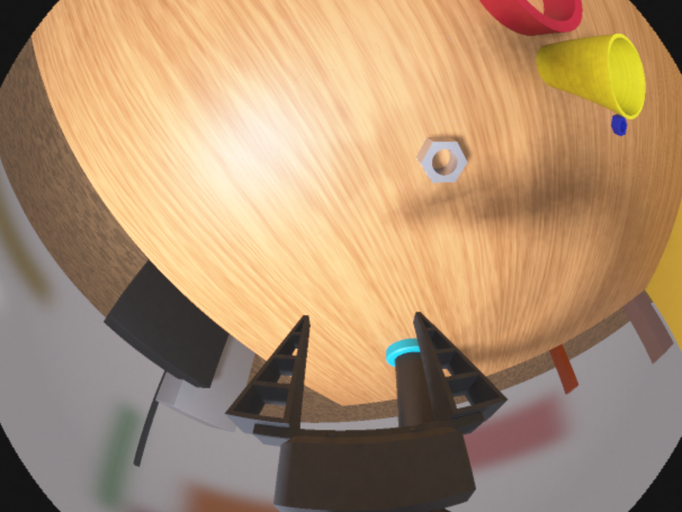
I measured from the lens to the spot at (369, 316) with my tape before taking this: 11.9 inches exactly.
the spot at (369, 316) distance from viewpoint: 11.9 inches
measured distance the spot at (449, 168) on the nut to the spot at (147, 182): 11.8 inches
